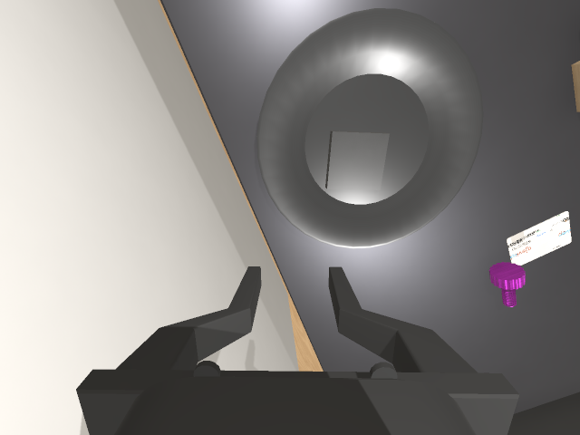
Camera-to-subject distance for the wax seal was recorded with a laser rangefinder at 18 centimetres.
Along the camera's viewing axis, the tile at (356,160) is 31 centimetres out.
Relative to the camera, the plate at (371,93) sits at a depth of 29 centimetres.
